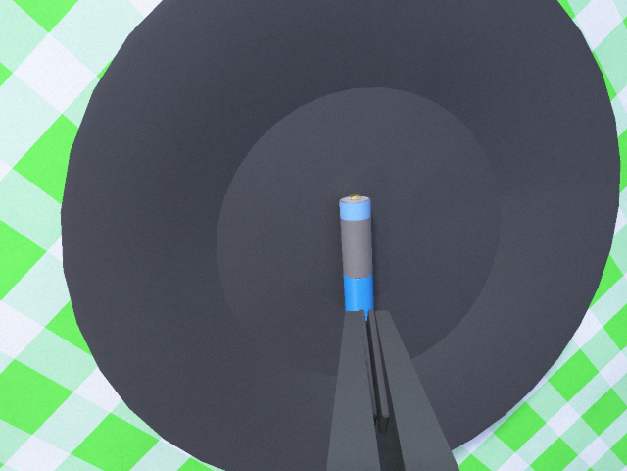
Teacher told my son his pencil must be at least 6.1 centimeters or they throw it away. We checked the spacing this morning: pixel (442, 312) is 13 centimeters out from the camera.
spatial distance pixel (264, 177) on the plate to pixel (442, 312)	7.6 centimeters
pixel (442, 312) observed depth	13 centimeters
